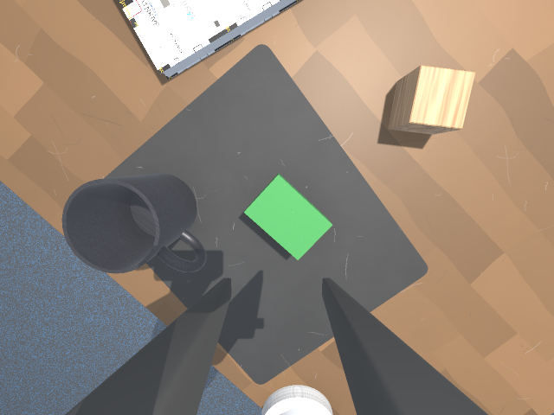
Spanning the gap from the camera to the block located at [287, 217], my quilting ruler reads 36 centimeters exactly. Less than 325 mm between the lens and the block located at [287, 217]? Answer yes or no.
no
